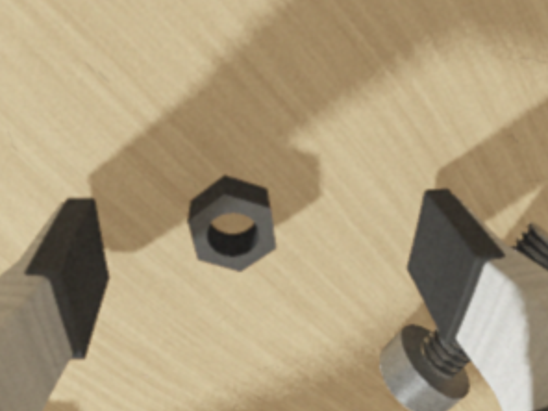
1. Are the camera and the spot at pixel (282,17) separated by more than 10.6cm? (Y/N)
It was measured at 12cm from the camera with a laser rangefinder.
Y.
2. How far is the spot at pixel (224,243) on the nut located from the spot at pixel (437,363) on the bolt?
9.8cm.
